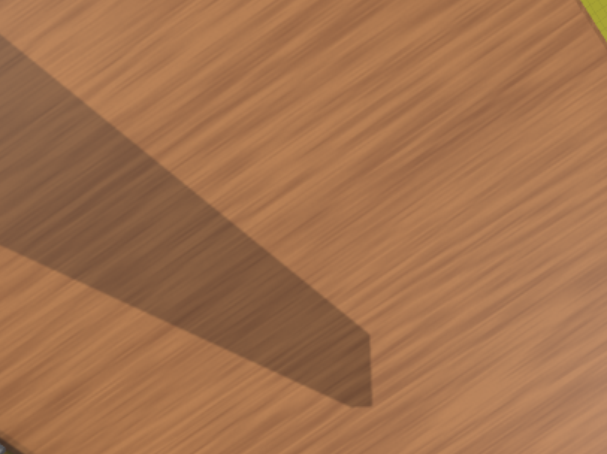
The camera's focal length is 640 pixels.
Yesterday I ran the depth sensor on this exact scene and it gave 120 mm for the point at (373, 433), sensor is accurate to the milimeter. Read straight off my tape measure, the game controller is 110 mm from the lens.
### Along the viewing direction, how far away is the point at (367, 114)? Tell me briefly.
115 mm from the camera.

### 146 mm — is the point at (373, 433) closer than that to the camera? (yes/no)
Yes

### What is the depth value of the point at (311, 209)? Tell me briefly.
117 mm.

